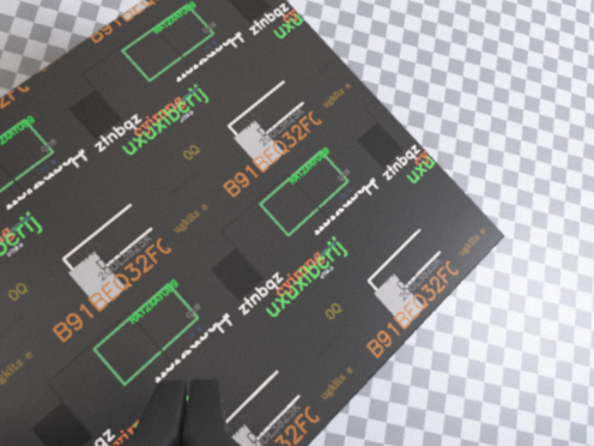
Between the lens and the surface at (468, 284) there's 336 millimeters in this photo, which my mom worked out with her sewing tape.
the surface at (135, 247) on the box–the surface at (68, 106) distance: 49 millimeters
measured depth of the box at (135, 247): 207 millimeters
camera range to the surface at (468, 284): 336 millimeters
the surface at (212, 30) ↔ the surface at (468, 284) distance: 178 millimeters
